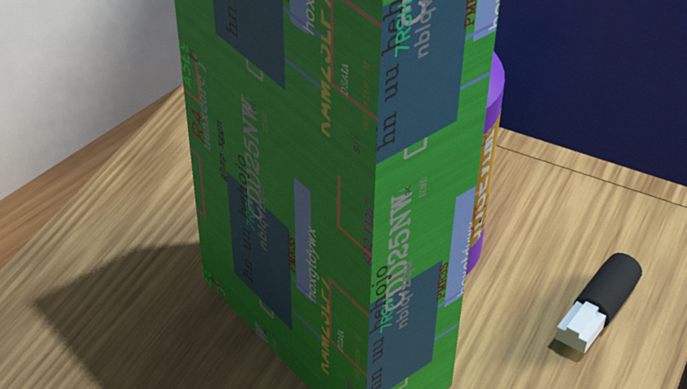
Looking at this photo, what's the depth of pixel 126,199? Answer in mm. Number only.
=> 468
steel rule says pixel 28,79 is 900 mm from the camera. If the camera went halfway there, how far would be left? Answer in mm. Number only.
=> 450
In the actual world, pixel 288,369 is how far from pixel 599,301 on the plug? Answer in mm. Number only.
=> 113
